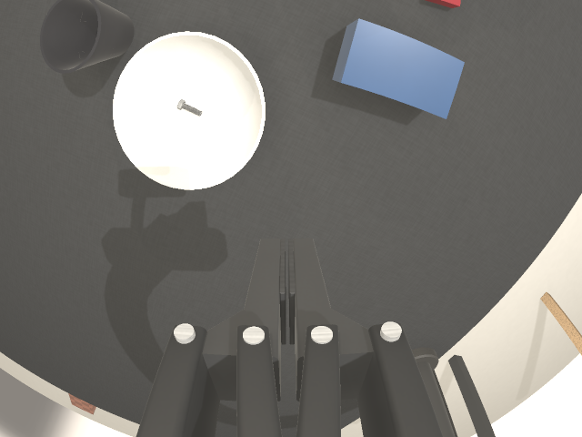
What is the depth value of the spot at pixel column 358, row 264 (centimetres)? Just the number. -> 37.3
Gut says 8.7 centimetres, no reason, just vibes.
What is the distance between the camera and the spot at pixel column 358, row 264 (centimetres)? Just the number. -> 37.3
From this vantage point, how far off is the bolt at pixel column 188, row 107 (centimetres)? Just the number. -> 26.6
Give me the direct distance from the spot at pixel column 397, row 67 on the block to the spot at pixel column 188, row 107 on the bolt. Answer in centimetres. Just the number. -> 19.4
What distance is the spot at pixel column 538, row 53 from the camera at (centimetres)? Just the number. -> 23.5
